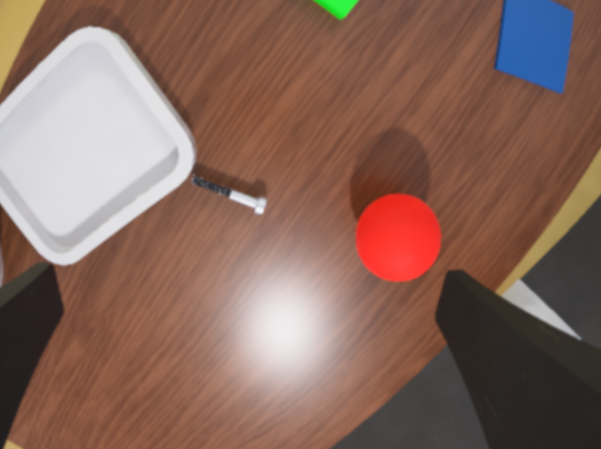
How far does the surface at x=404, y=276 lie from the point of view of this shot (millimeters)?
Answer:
203
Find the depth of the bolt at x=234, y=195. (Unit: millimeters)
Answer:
213
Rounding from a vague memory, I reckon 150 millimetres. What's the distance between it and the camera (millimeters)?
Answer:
213
